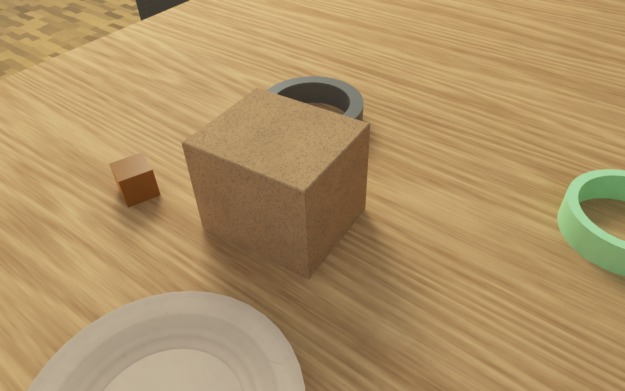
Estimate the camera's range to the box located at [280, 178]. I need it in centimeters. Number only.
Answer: 30.5
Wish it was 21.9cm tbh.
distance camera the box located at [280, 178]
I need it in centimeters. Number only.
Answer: 30.5
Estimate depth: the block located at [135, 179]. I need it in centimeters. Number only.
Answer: 40.1
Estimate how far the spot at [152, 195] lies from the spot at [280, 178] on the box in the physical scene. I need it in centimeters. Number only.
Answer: 16.2
